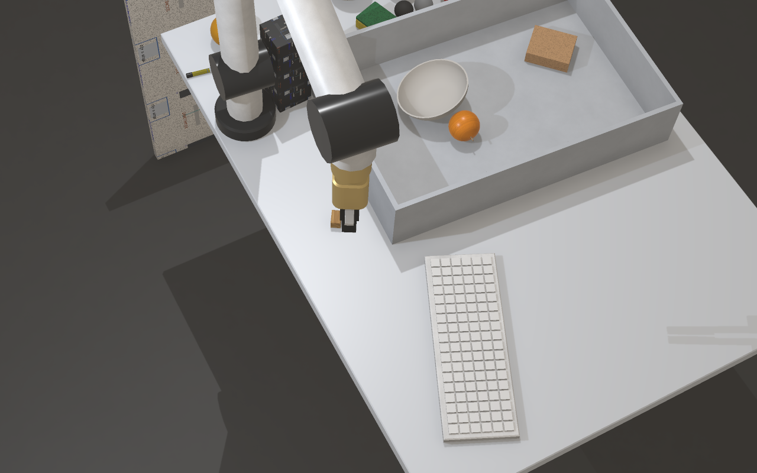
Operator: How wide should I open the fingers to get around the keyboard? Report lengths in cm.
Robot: Approximately 13 cm.
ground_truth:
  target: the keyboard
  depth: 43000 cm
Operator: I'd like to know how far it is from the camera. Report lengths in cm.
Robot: Roughly 219 cm. The 43000 cm figure must have the wrong number or unit.
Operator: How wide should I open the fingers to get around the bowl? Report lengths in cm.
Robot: About 14 cm.
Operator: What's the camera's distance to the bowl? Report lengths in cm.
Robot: 248 cm.
